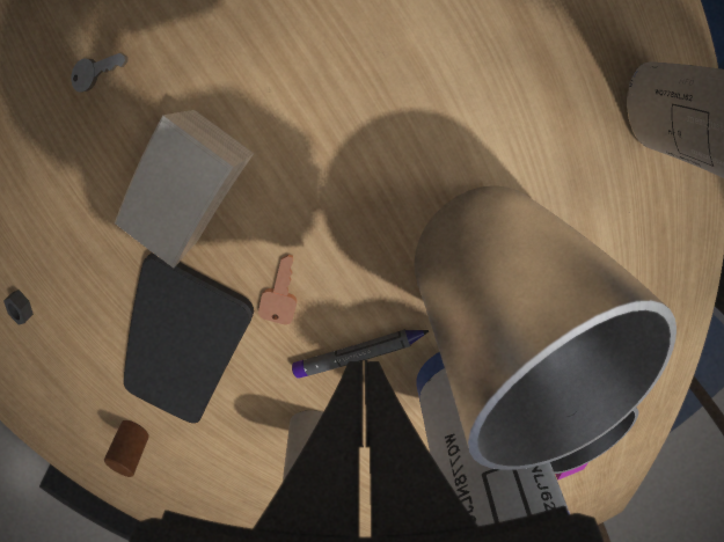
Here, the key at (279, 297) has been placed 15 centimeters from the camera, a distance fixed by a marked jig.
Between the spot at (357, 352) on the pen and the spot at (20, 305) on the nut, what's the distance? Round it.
It comes to 24 centimeters.

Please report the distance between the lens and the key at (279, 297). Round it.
No need to estimate: it's 15 centimeters.

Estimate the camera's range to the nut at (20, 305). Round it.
That's 14 centimeters.

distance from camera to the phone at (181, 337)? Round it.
The depth is 16 centimeters.

